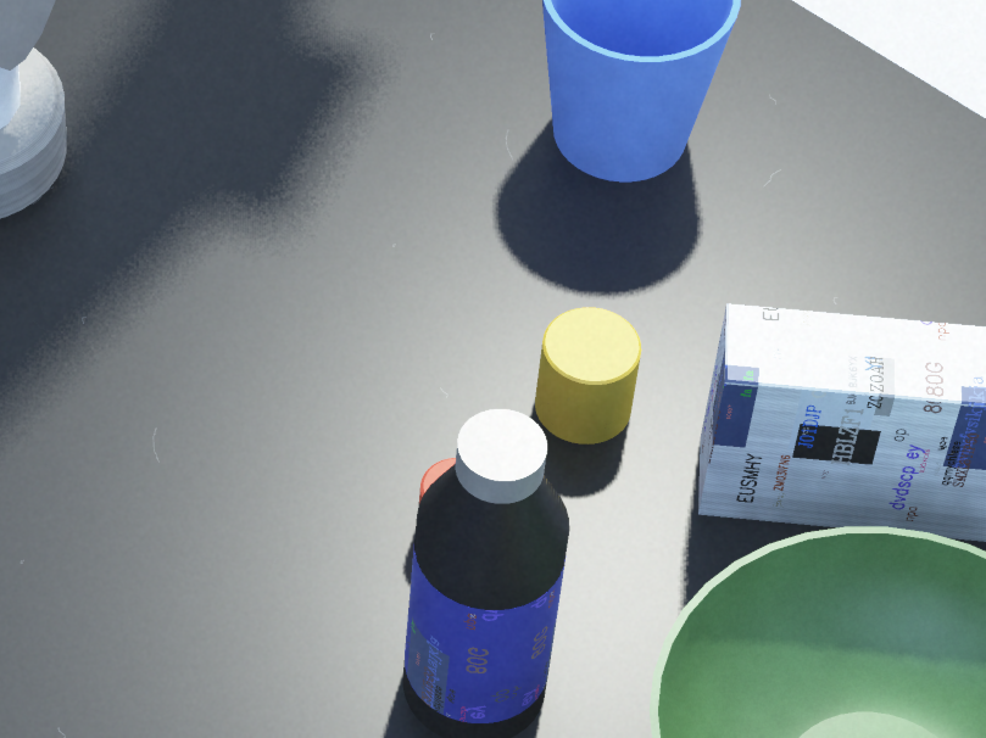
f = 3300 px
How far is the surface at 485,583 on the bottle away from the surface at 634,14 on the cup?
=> It comes to 346 mm.
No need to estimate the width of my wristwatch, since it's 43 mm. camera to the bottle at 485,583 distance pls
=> Depth: 1123 mm.
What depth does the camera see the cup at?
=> 1379 mm from the camera.
